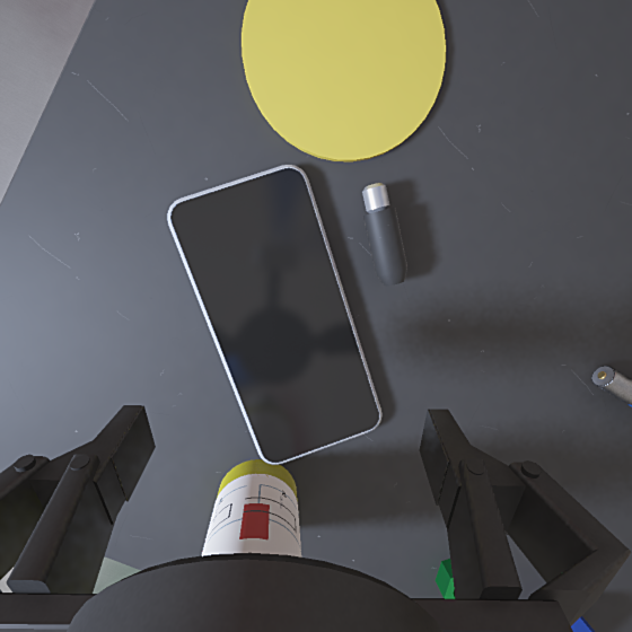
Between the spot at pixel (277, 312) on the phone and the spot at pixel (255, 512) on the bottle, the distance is 10 cm.
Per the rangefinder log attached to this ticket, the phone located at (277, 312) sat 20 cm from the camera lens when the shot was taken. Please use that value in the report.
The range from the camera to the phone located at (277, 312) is 20 cm.
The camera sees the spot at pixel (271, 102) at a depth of 19 cm.
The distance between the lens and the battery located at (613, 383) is 22 cm.
